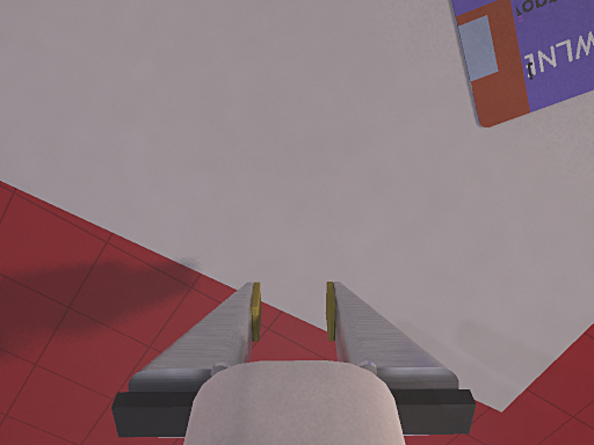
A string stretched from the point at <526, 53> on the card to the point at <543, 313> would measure 11.6cm.
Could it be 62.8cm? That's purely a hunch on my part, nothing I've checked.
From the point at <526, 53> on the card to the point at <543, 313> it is 11.6cm.
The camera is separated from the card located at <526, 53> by 17.1cm.
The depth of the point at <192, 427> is 10.4cm.
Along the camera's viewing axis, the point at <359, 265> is 20.9cm out.
